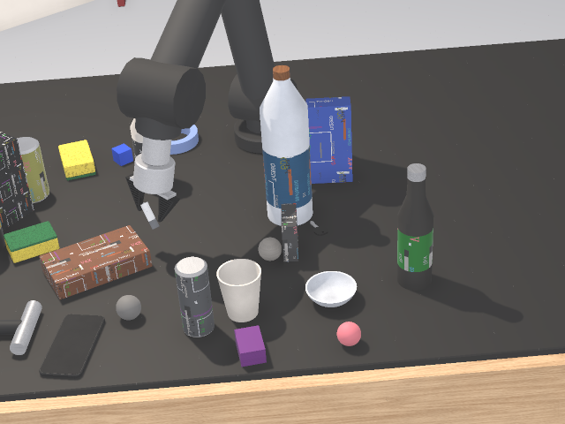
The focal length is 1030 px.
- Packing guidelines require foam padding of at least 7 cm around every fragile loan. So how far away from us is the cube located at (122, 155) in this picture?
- 217 cm
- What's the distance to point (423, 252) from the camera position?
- 175 cm
